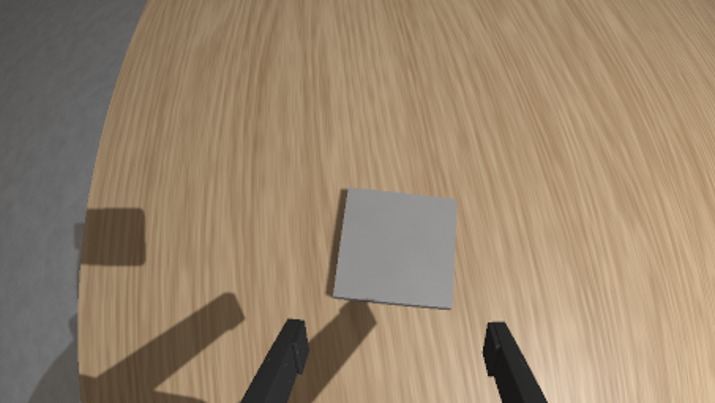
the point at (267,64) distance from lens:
12 inches
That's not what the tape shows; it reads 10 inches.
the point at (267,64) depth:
10 inches
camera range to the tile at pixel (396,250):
7 inches
